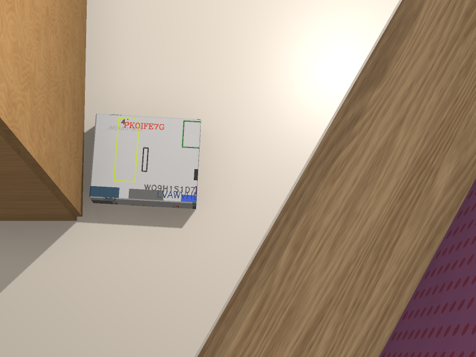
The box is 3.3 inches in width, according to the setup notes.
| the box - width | 3.3 inches |
